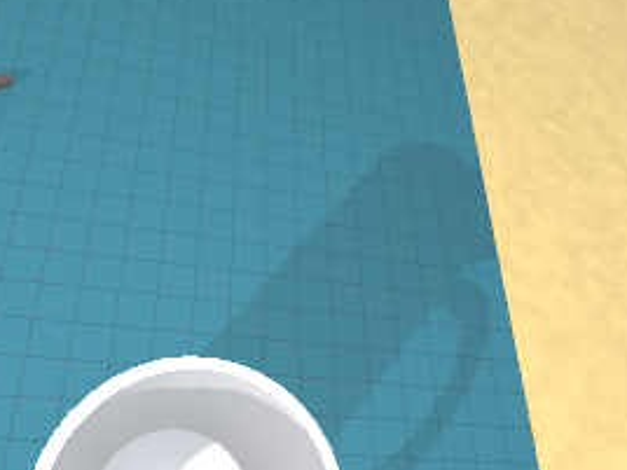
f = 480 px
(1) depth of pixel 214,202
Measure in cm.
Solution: ~25.4 cm.
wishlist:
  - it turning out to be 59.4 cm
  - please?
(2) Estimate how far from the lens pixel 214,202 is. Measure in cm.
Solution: ~25.4 cm.
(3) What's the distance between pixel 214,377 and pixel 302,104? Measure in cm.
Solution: ~22.5 cm.
